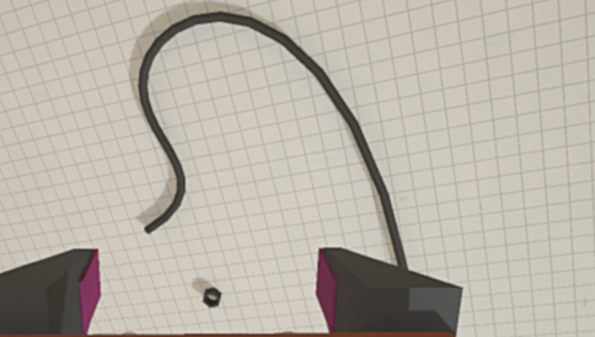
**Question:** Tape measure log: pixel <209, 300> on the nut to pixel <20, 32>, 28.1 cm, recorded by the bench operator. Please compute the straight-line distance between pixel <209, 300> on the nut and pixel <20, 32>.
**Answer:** 28.1 cm.

